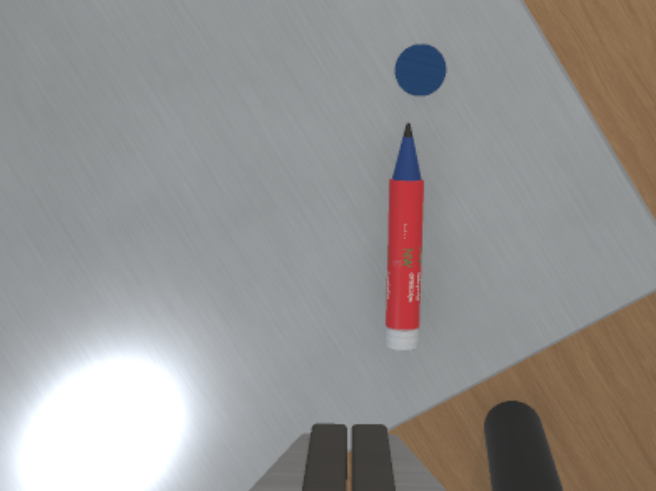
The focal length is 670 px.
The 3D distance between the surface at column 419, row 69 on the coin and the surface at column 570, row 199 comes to 9.7 cm.
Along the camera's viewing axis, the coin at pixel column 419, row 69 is 32.5 cm out.
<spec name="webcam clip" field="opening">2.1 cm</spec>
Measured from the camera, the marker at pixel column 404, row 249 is 32.6 cm away.
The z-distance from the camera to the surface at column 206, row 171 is 35.5 cm.
